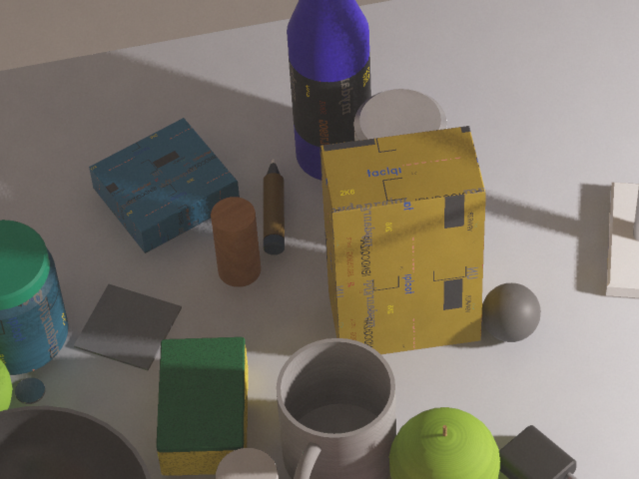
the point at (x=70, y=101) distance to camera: 1.71 metres.
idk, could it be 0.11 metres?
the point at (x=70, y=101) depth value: 1.71 metres.
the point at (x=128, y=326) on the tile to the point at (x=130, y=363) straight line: 0.03 metres.
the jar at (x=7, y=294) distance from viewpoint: 1.48 metres.
